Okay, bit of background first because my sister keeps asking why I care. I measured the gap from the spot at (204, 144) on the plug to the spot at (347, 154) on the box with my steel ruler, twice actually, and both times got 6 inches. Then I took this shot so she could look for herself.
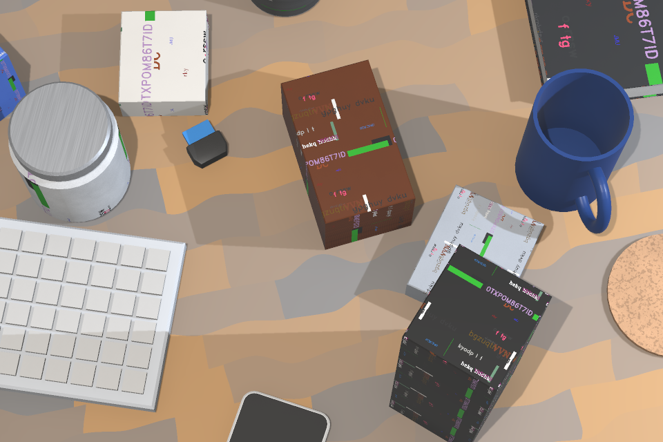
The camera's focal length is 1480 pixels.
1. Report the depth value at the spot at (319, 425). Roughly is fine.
That's 52 inches.
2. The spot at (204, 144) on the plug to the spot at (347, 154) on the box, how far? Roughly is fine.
It comes to 6 inches.
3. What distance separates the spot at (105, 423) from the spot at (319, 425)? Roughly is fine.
Straight line: 8 inches.
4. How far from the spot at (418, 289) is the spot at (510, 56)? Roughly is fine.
It comes to 11 inches.
